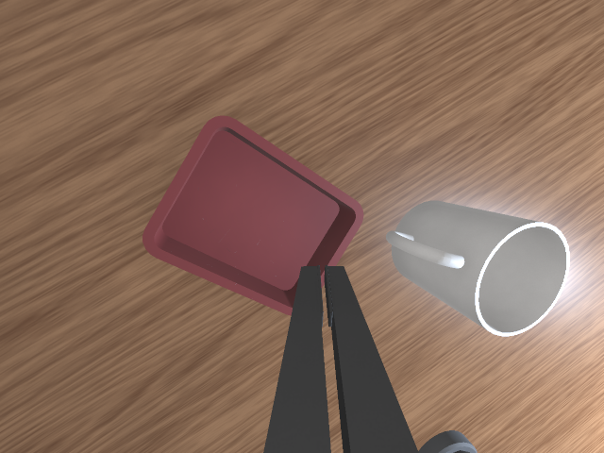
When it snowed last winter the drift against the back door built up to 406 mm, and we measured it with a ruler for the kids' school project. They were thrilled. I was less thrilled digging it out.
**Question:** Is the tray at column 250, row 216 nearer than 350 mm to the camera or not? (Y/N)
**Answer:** Y

